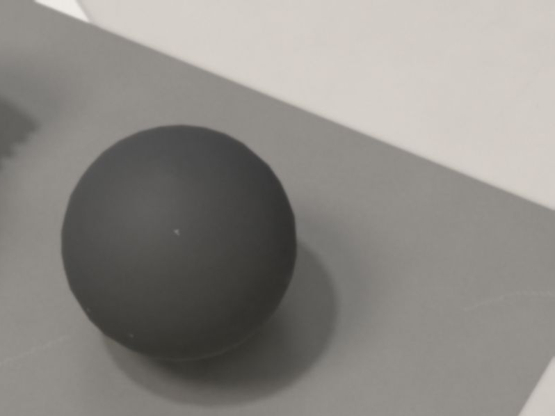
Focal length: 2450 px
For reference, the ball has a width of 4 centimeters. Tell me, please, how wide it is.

4 centimeters

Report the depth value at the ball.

approximately 40.4 centimeters

